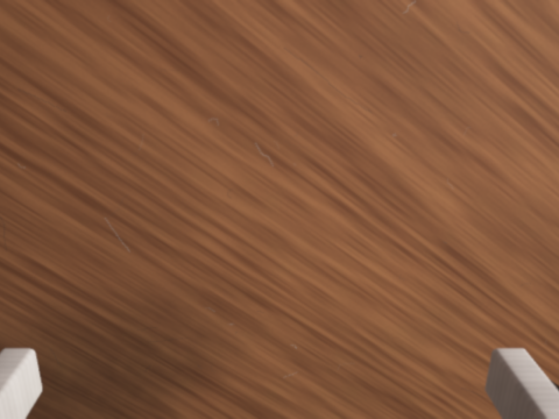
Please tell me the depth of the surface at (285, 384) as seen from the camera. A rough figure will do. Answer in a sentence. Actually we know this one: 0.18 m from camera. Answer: That's 0.18 m.
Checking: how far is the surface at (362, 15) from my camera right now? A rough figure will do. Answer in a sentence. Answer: The camera is 0.14 m from the surface at (362, 15).
